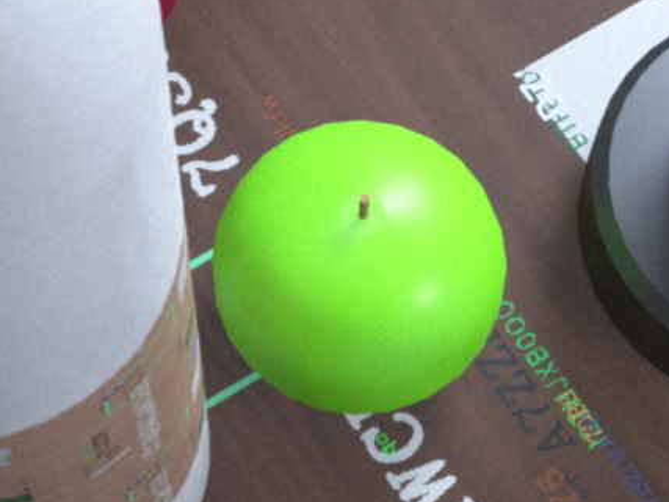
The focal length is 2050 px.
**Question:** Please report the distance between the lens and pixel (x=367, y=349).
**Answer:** 49 cm

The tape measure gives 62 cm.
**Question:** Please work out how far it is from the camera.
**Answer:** 62 cm

